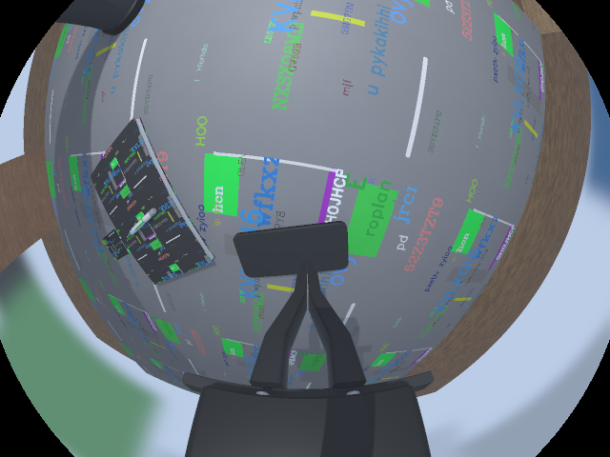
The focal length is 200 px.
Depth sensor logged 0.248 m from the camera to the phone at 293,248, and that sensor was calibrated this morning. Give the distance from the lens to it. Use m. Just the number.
0.248

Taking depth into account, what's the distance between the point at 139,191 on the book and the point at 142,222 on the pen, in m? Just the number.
0.043

